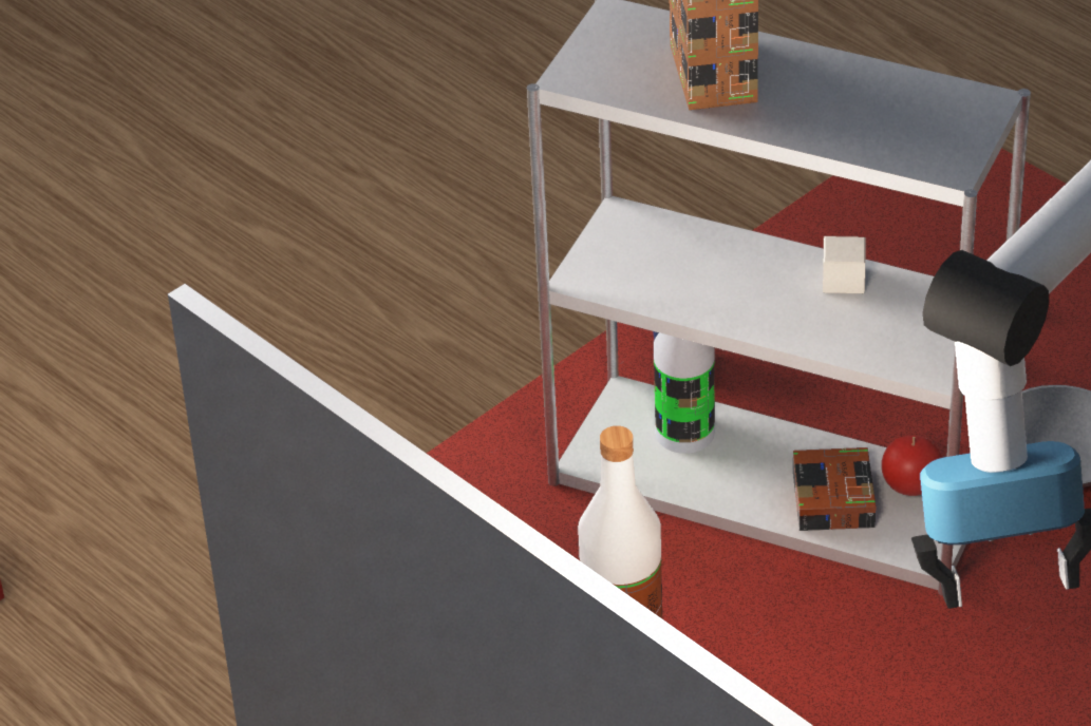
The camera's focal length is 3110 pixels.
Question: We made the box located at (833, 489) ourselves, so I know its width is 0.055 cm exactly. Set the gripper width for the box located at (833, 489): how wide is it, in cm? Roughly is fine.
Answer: 0.055 cm can't be right. It looks like about 8 cm.

